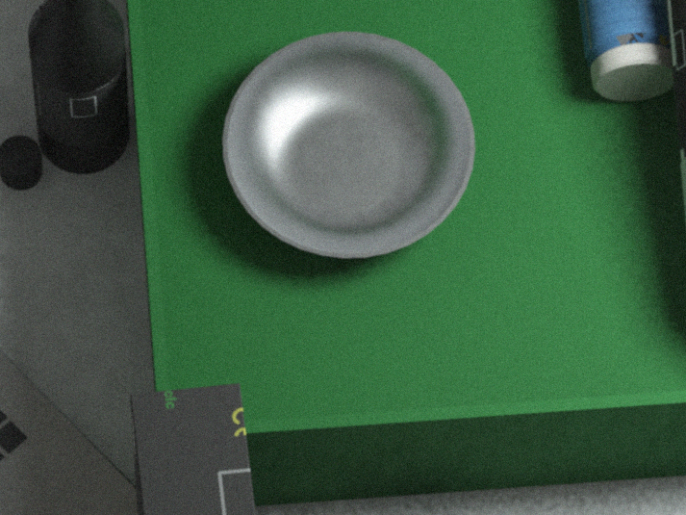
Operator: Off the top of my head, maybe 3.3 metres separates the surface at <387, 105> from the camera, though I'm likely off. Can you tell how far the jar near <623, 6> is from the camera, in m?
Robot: approximately 2.8 metres
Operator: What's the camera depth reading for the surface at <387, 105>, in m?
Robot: approximately 2.82 metres
